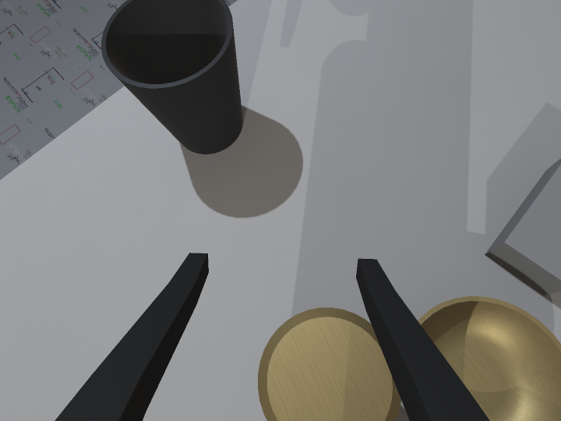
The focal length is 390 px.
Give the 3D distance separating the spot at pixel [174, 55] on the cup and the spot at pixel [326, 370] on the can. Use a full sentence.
The vector from the spot at pixel [174, 55] on the cup to the spot at pixel [326, 370] on the can has a length of 10.3 in.

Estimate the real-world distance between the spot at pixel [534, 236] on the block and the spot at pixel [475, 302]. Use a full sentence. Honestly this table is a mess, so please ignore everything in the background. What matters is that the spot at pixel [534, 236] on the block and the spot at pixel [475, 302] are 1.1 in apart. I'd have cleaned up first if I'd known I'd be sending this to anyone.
The direct distance between the spot at pixel [534, 236] on the block and the spot at pixel [475, 302] works out to 1.1 in.

